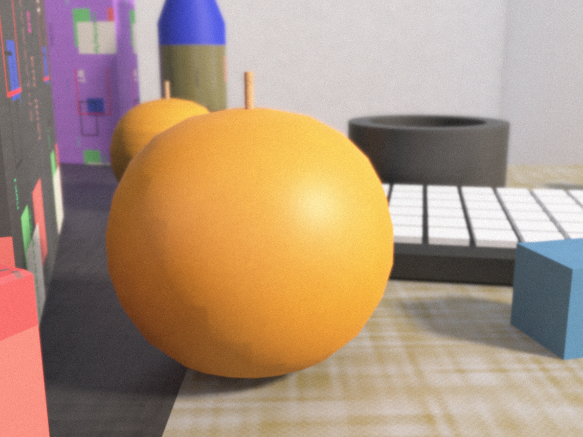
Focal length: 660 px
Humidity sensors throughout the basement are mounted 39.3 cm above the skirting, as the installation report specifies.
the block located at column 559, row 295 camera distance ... 20.1 cm
